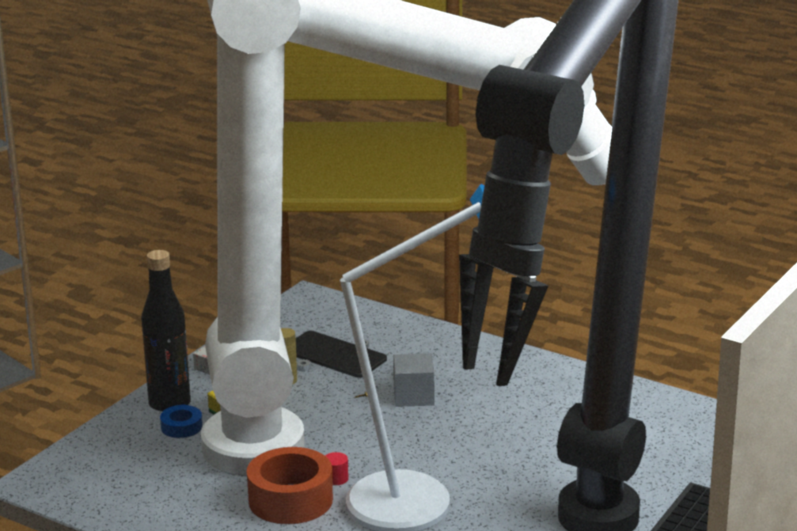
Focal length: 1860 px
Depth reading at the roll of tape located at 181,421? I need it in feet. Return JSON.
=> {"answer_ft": 8.4}
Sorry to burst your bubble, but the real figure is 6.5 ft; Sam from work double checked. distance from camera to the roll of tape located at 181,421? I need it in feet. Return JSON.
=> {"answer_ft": 6.5}
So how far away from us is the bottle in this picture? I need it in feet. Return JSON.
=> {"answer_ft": 6.5}
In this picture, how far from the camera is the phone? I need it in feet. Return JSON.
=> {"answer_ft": 7}
